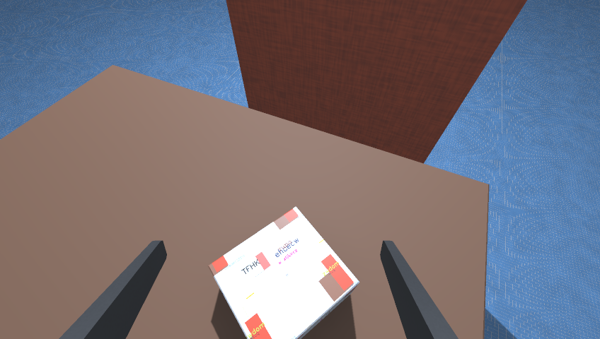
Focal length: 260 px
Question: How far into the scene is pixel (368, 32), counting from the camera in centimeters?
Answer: 53.3 centimeters

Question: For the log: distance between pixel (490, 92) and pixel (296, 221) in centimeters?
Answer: 176.4 centimeters

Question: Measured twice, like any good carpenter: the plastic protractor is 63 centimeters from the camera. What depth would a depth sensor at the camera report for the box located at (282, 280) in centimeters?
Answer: 18.5 centimeters

